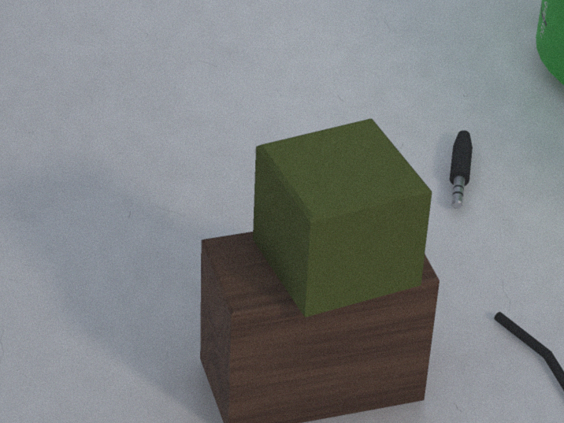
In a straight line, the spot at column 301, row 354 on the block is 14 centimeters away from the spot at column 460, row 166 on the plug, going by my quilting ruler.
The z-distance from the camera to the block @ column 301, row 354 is 49.5 centimeters.
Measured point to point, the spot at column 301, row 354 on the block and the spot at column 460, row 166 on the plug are 14 centimeters apart.
